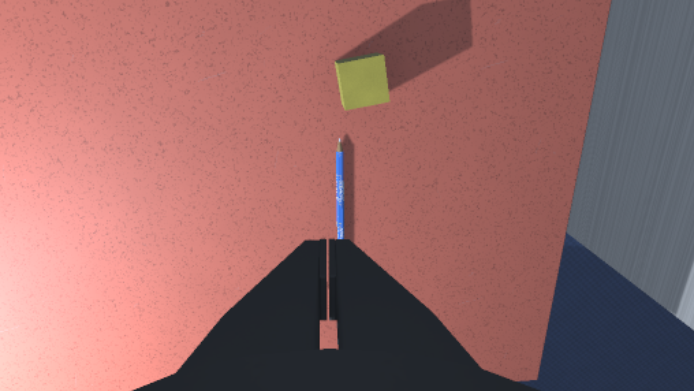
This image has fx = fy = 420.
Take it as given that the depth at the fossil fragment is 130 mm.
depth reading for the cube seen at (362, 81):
347 mm
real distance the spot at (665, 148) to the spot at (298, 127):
617 mm
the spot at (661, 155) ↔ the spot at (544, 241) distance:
378 mm
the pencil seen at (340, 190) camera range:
415 mm
